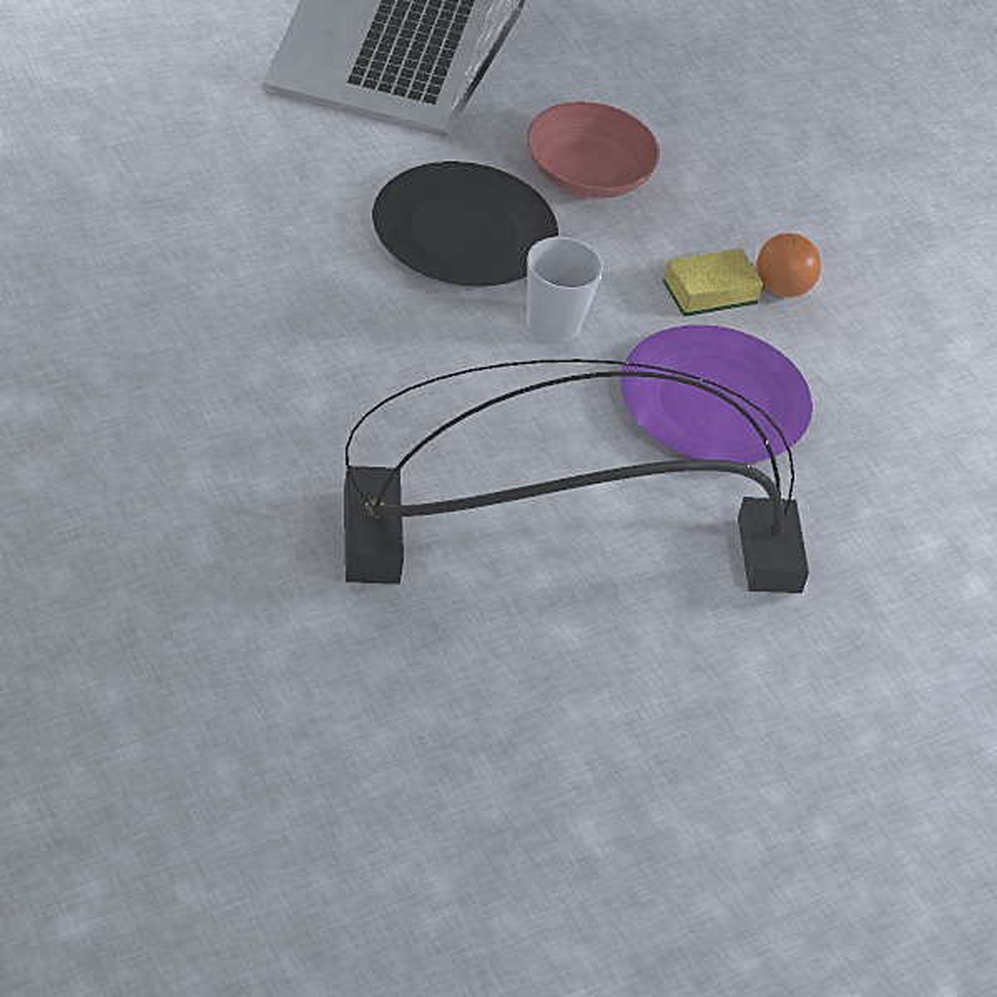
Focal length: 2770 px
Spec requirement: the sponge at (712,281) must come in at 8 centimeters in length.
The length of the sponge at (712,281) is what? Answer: 11 centimeters.
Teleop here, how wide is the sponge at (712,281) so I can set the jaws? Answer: 7 centimeters.
